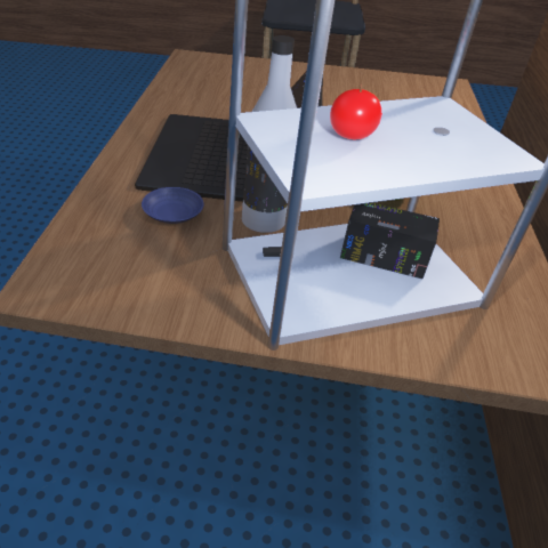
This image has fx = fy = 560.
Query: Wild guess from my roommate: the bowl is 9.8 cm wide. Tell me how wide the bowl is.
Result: about 10.4 cm
